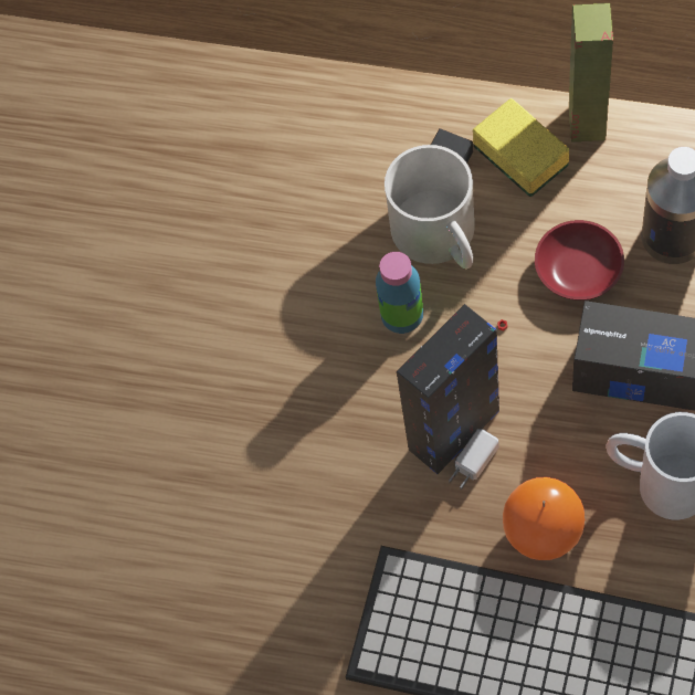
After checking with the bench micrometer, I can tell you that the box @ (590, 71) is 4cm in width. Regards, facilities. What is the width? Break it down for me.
Physical size: about 4.0 cm (from the question)
No estimate is needed, so the answer is 4.0 cm.
